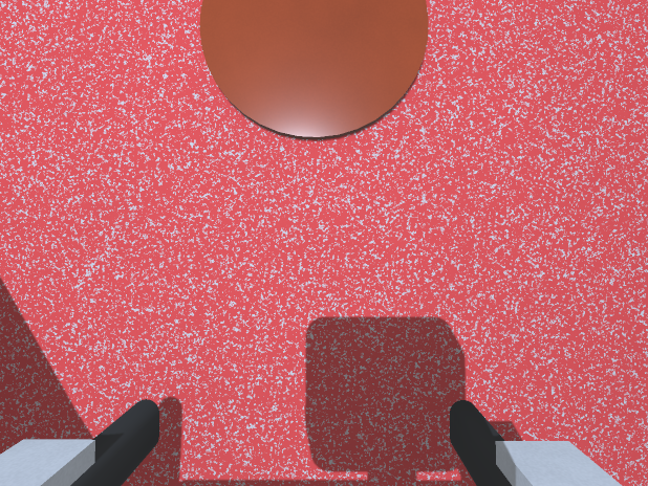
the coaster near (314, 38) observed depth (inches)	6
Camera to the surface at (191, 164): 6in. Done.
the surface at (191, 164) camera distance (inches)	6
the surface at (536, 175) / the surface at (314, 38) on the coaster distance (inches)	4
